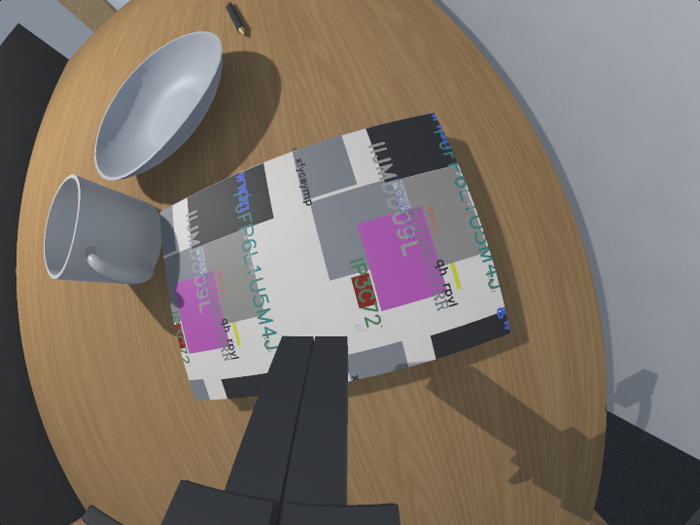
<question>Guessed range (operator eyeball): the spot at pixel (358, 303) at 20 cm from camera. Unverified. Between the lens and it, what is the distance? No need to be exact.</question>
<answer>Roughly 15 cm from the viewpoint.</answer>
